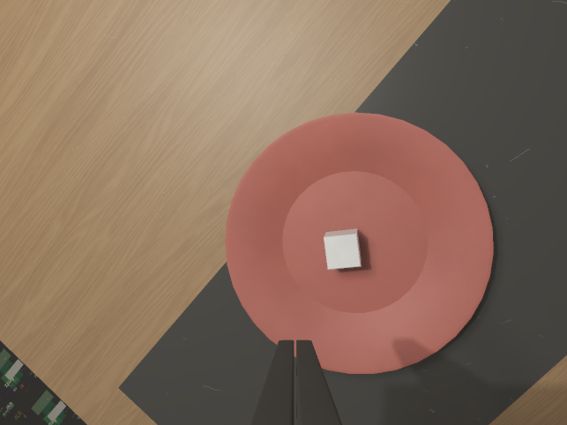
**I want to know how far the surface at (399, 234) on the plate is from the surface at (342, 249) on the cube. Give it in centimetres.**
roughly 4.8 centimetres

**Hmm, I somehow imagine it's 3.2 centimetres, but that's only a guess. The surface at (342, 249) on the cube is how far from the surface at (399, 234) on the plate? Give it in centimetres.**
4.8 centimetres

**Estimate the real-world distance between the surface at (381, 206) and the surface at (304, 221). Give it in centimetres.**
5.9 centimetres or so.

